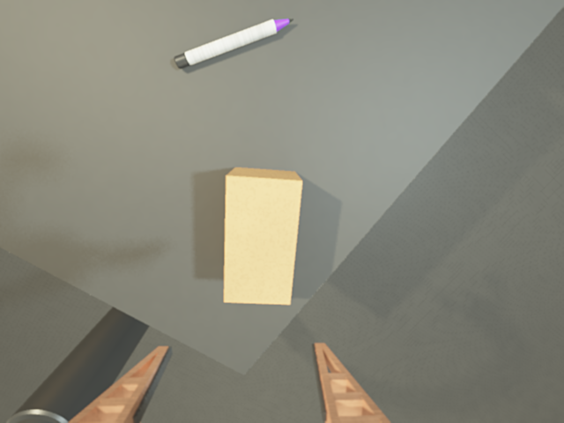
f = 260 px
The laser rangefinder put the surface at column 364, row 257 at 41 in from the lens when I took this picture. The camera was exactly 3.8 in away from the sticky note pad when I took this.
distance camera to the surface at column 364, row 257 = 41 in
